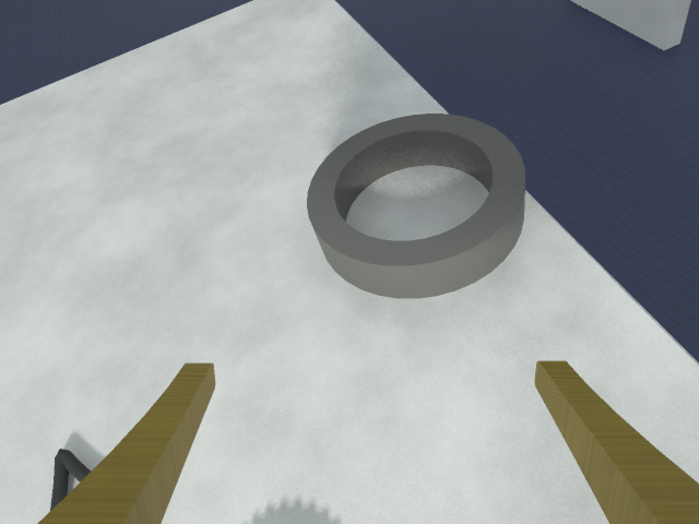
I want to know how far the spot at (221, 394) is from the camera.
23.3 cm
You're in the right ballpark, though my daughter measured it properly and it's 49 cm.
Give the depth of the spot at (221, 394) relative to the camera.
49 cm
